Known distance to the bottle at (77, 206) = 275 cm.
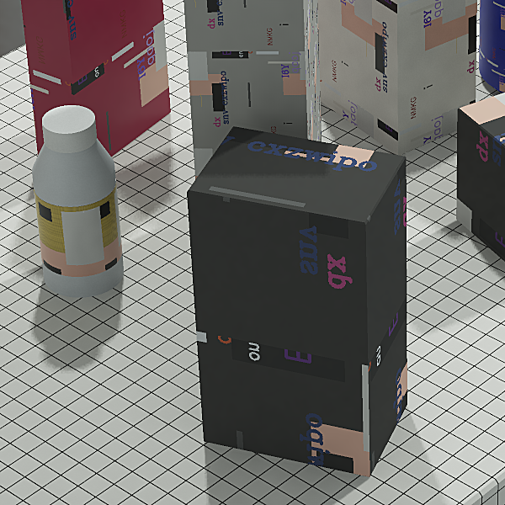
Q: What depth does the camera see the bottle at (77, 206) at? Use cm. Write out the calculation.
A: Distance = 275.0 cm (from the question)
So the depth is 275.0 cm.
